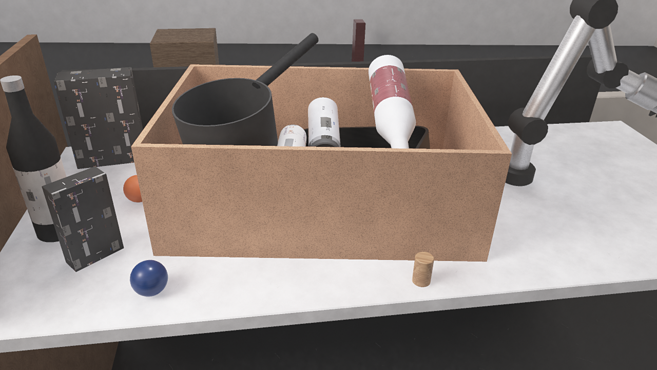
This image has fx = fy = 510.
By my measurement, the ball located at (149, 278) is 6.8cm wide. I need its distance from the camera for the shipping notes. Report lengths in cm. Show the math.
True span: about 6.8 cm, as given
Opposite edges: (130, 278), (167, 278)
Apparent span = 167 - 130 = 37 px
Depth = focal length * true span / apparent span = 510 * 6.8 / 37 = 93.7 cm
